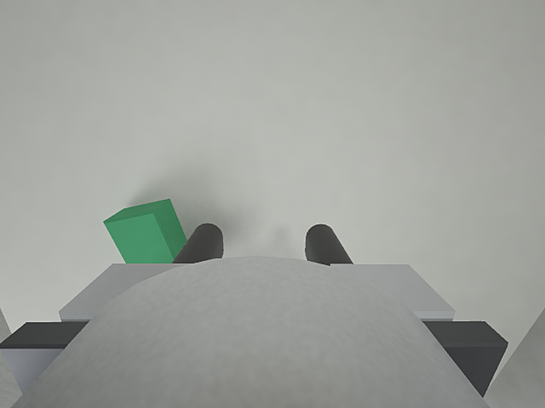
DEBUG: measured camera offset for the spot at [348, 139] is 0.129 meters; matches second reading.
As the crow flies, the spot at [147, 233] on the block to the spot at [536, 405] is 0.446 meters.
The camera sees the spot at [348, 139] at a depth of 0.129 meters.
